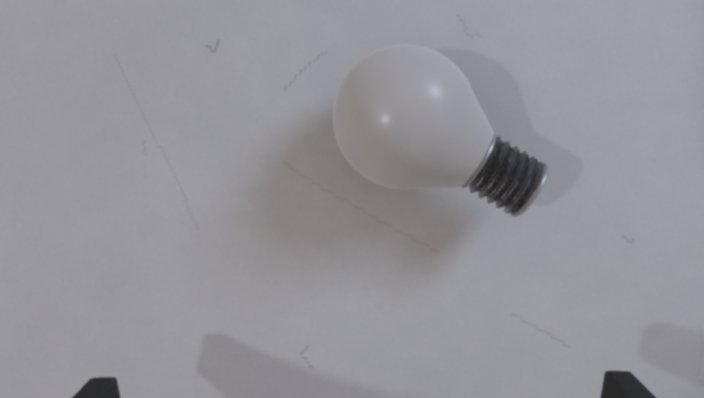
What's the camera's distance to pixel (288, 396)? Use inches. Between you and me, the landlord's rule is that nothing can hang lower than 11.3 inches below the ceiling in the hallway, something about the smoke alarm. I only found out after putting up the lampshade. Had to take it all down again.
5.7
